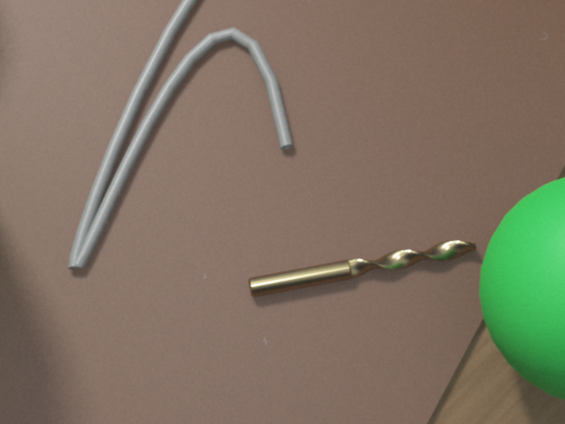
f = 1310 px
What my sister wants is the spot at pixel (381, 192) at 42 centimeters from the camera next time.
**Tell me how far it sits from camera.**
approximately 42.5 centimeters

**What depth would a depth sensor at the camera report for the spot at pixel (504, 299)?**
approximately 36.4 centimeters

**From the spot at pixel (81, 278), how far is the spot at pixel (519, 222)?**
approximately 14 centimeters

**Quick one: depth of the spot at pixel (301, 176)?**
approximately 42.7 centimeters

